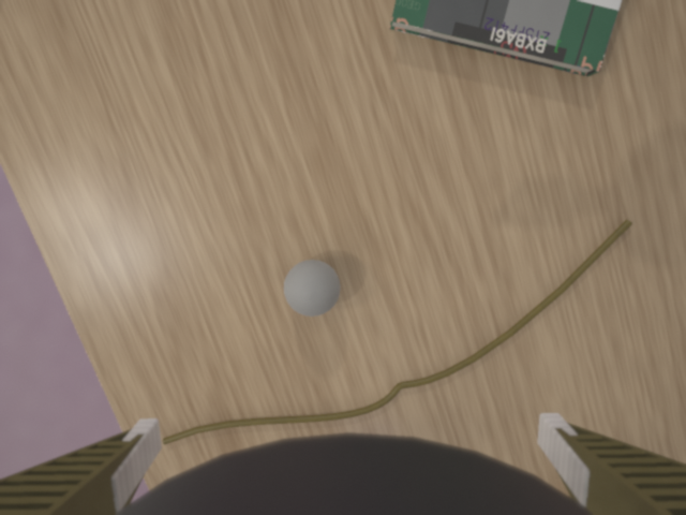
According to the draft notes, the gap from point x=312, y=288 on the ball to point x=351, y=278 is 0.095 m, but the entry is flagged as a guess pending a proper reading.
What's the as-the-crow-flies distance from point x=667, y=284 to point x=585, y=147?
0.121 m
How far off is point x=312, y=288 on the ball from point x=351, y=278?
0.047 m
